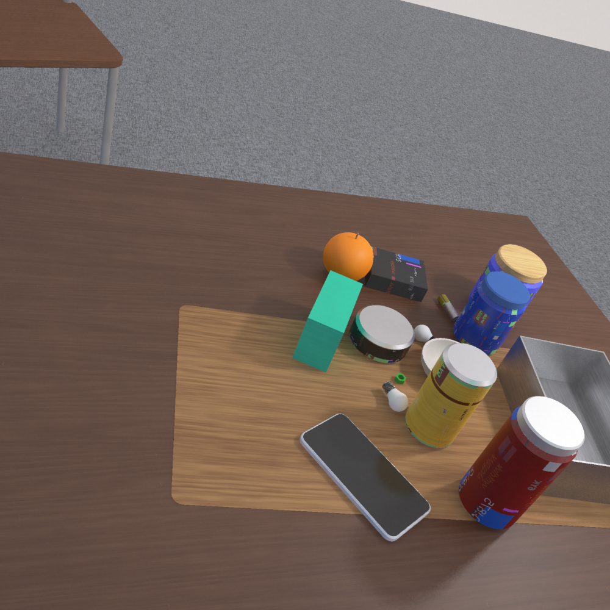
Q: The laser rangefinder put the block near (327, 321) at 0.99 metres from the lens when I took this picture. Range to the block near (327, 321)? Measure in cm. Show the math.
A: Depth: about 99.0 cm (from the question)
There's nothing to calculate: the depth is 99.0 cm.
